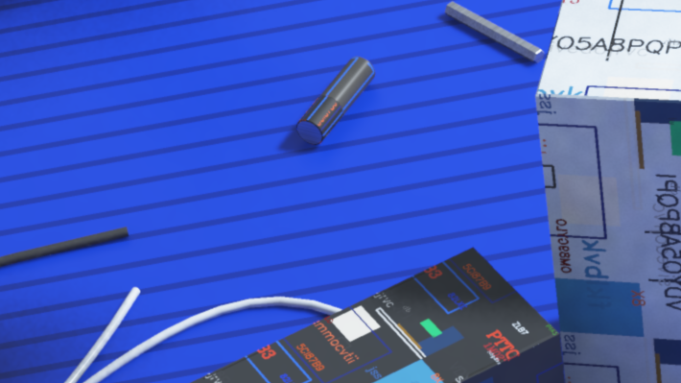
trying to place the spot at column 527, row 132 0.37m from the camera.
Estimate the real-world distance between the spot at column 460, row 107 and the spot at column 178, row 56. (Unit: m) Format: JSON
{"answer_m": 0.15}

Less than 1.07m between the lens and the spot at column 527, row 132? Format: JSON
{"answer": false}

